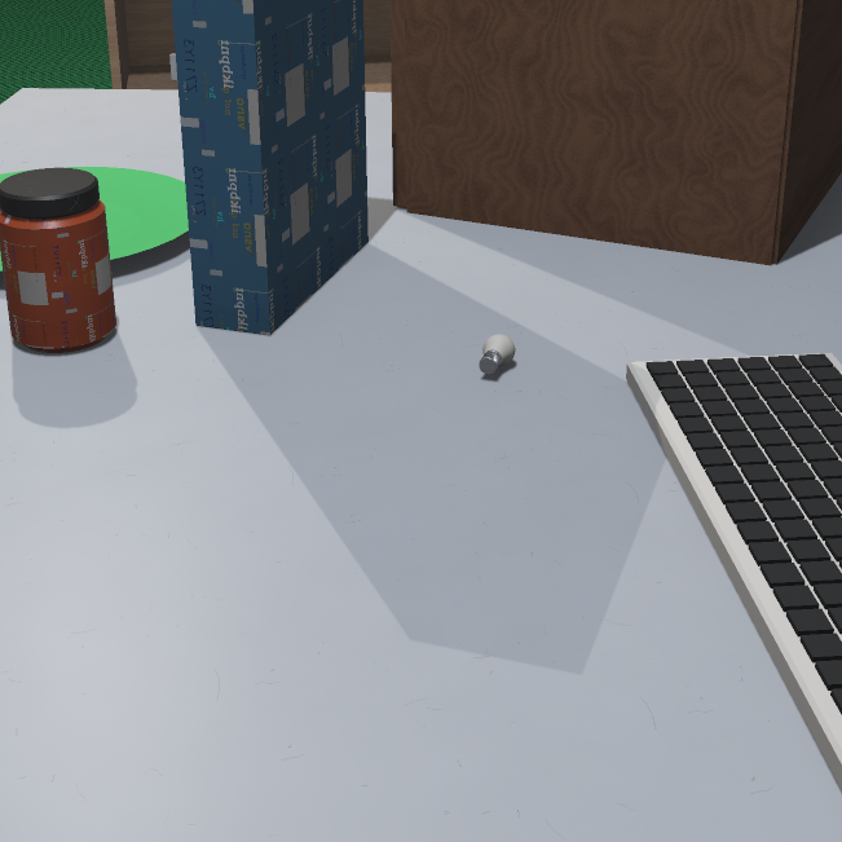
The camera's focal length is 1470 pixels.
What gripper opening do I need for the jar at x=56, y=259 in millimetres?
68
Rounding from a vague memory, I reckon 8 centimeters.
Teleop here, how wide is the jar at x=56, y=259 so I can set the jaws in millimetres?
68
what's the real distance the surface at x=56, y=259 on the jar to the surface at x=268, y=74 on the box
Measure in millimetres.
180
